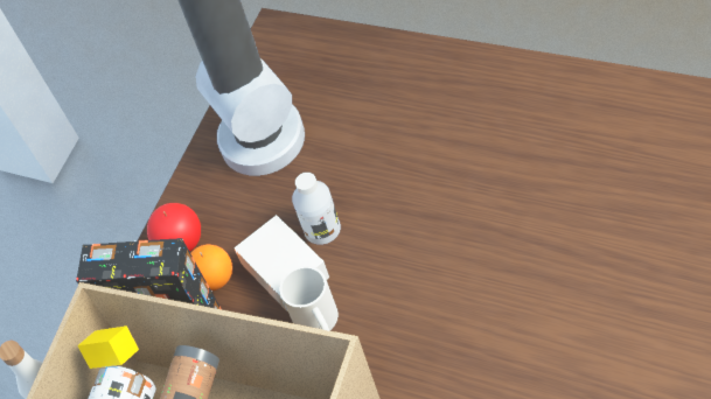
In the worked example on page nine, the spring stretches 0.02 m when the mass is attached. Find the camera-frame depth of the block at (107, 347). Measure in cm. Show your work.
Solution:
True size ≈ 7.3 cm
Opposite edges: (85, 360), (131, 334)
Size in the image = √((131 - 85)² + (360 - 334)²) = 53 px
Focal length ≈ 1130 px
Distance from the camera = focal length · true size / size in the image = 1130 · 7.3 / 53 = 155.6 cm
